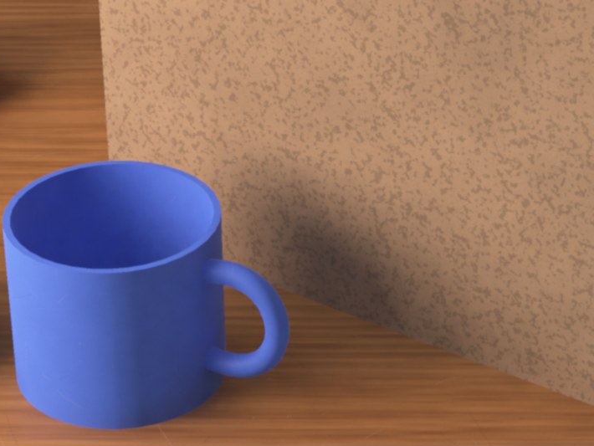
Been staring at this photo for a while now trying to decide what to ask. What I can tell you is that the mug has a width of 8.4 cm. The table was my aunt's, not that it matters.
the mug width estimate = 8.4 cm.
